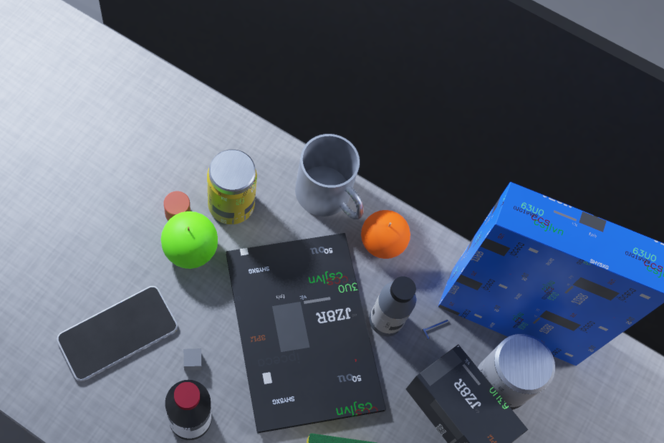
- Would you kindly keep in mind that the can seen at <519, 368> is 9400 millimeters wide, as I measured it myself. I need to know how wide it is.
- I think there's been a mix-up: it looks like 81 millimeters, not 9400 millimeters.
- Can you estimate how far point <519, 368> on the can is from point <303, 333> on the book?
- ~281 millimeters
